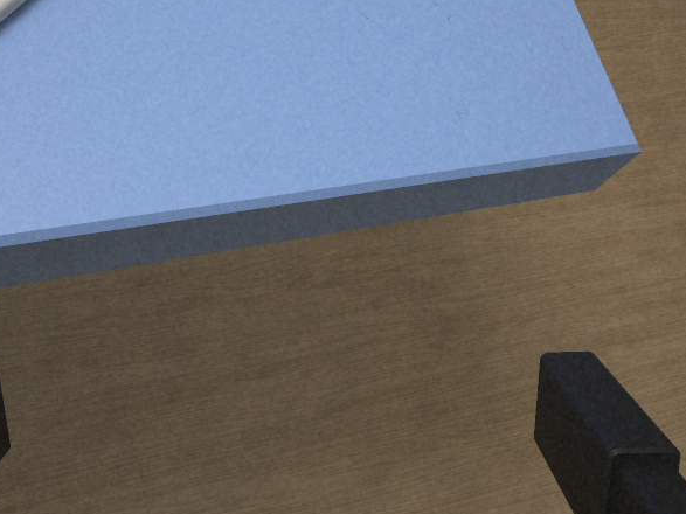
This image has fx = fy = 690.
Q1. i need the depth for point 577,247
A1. 1.273 m

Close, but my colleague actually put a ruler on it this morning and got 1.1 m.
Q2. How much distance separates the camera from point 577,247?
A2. 1.1 m

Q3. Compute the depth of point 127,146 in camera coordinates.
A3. 0.147 m

